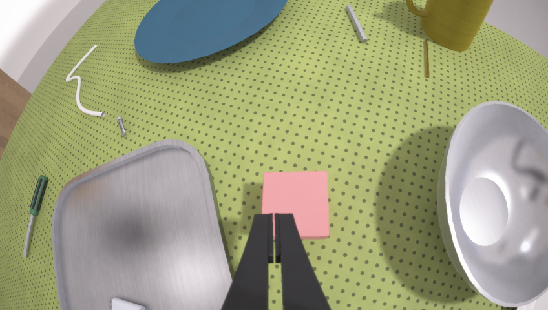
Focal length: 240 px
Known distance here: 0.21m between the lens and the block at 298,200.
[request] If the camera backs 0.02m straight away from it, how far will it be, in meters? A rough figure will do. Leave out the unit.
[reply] 0.23
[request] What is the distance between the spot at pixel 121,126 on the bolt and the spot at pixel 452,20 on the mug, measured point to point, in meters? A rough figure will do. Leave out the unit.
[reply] 0.55
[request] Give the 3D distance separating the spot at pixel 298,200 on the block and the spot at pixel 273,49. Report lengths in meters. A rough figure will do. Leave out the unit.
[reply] 0.26
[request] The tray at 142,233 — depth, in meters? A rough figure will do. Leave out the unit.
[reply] 0.28
